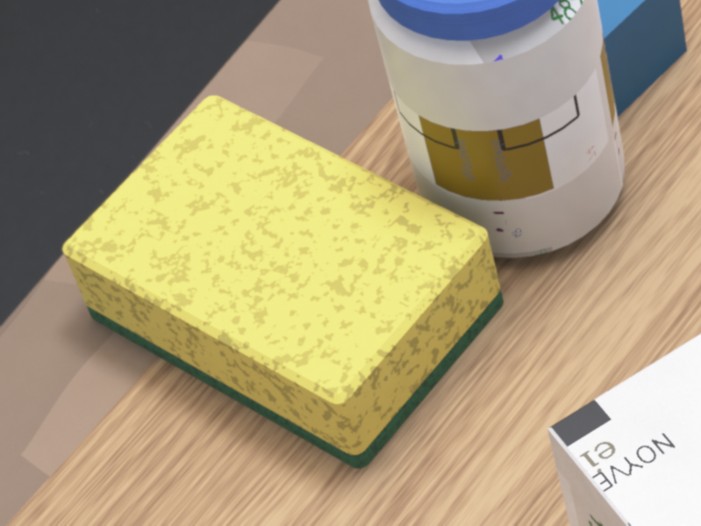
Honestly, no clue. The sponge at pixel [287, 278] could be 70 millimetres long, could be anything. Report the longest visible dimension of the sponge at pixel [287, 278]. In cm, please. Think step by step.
Depth ~ 80.5 cm
Edges: (125, 181), (451, 366)
Size in pixels = sqrt((451 - 125)**2 + (366 - 181)**2) = 375 px
Focal length ~ 2700 px
True size = depth * size in pixels / focal length = 80.5 * 375 / 2700 = 11.2 cm
